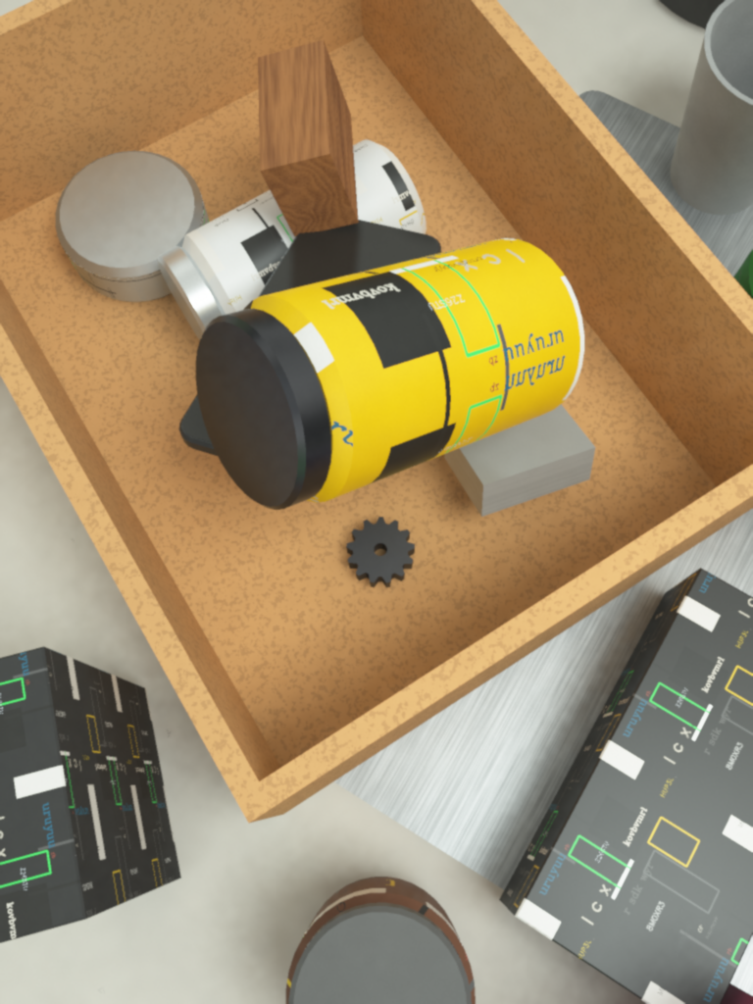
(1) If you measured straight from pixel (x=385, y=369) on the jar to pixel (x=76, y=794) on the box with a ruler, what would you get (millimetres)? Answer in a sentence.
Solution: It comes to 190 mm.
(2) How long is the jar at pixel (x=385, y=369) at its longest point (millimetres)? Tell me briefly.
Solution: Somewhere around 160 mm.
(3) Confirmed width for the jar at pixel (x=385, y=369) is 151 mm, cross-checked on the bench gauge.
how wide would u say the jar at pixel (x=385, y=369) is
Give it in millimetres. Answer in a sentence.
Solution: The stated value is 151 mm.
